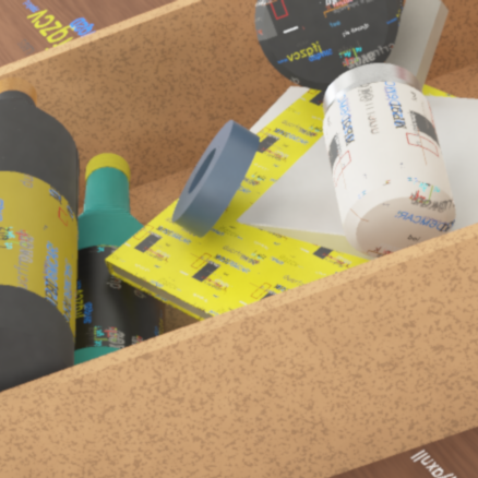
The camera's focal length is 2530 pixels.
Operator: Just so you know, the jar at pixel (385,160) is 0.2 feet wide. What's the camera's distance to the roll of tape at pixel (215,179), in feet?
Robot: 4.8 feet.
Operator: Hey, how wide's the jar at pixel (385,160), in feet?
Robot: 0.2 feet.
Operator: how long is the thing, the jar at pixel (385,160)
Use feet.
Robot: 0.4 feet.
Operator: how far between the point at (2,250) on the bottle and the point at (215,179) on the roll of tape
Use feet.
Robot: 0.4 feet.
